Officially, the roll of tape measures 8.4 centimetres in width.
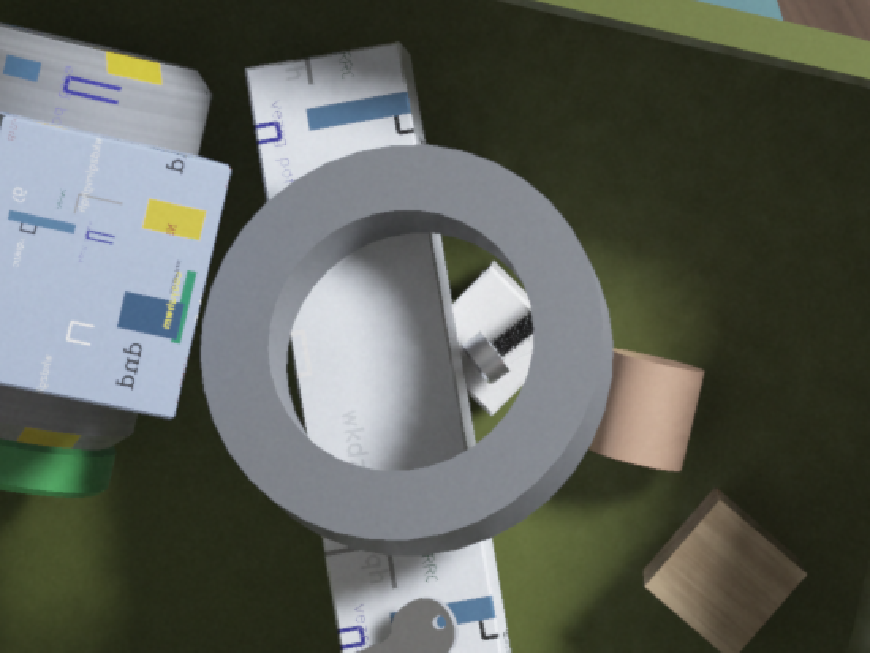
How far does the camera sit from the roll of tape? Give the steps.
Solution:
Real size = 8.4 cm (from the question)
Opposite edges: (227, 449), (584, 254)
Size in the image = sqrt((584 - 227)^2 + (449 - 254)^2) = 407 px
Focal length: about 3460 px
Depth = focal length * real size / size in the image = 3460 * 8.4 / 407 = 71.4 cm
